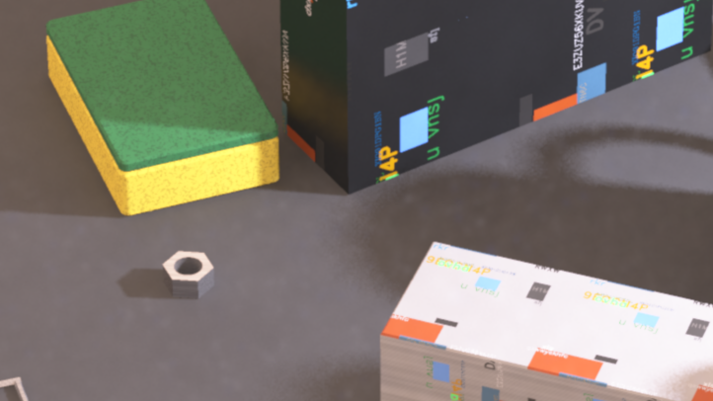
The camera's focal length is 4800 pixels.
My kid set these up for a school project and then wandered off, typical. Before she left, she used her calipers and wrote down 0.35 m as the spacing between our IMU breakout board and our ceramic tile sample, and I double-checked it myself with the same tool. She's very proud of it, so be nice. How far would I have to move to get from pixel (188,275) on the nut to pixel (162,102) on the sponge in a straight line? 0.09 m
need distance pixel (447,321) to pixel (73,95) 0.31 m
